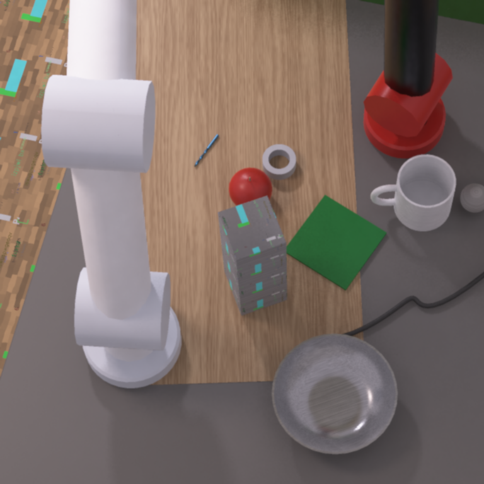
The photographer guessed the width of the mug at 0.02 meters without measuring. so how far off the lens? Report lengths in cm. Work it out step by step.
Real span ≈ 9.2 cm
Opposite edges: (398, 173), (449, 211)
Apparent span = √((449 - 398)² + (211 - 173)²) = 64 px
Focal length ≈ 1530 px
Depth = focal length · real span / apparent span = 1530 · 9.2 / 64 = 219.9 cm
